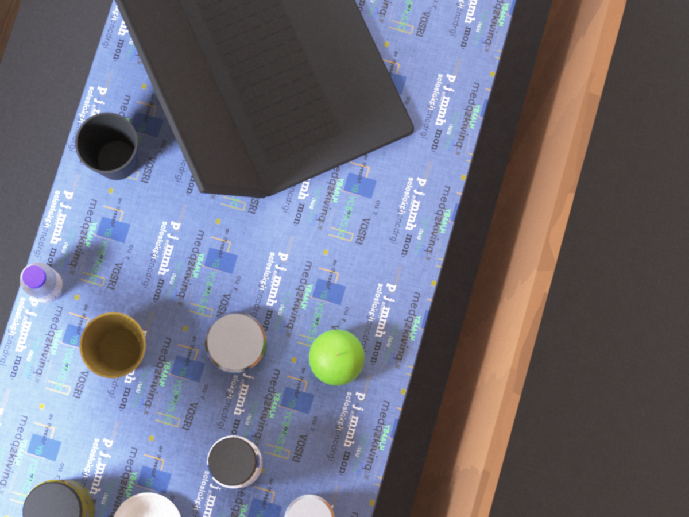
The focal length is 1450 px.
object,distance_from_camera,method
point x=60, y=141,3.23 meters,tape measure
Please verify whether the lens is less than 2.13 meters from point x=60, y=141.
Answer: No.
